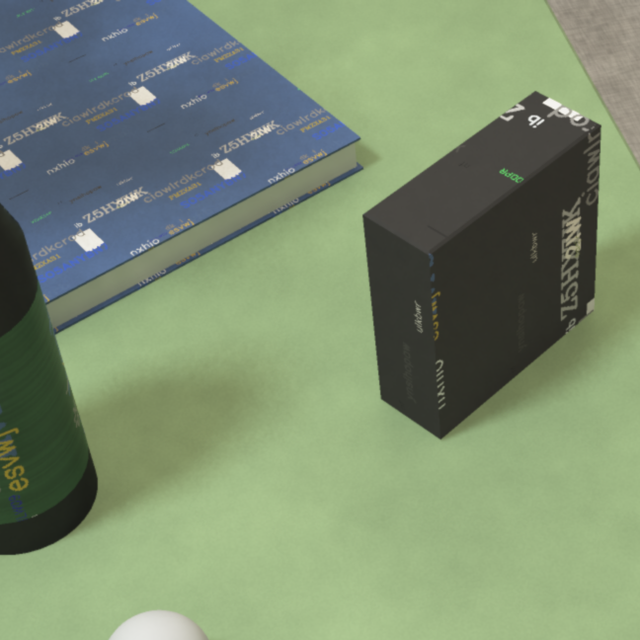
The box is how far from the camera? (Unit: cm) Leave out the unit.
48
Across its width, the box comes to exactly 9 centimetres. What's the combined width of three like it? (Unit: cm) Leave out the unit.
27
